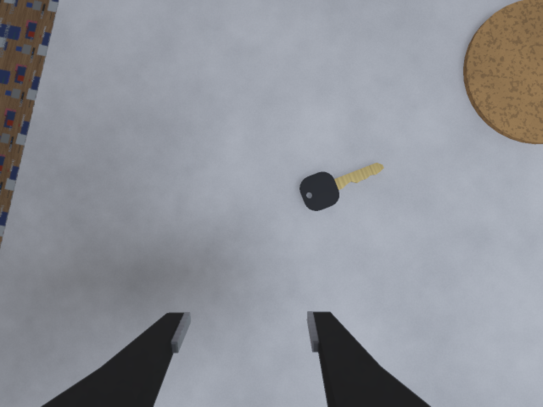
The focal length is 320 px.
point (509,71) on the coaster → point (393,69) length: 73 mm
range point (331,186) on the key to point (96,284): 167 mm
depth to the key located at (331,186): 208 mm
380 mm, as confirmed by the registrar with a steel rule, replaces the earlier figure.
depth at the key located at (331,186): 380 mm
